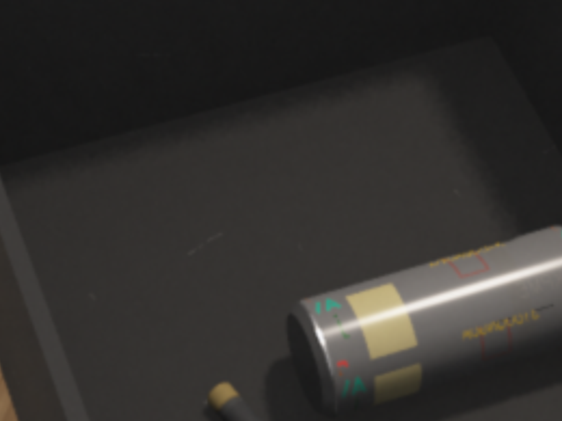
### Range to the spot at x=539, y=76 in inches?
39.7 in

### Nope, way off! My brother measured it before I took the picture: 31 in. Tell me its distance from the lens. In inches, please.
31 in

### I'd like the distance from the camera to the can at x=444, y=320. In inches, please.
27.3 in

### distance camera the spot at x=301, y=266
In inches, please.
29.6 in

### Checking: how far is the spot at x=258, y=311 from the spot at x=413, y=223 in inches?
2.8 in

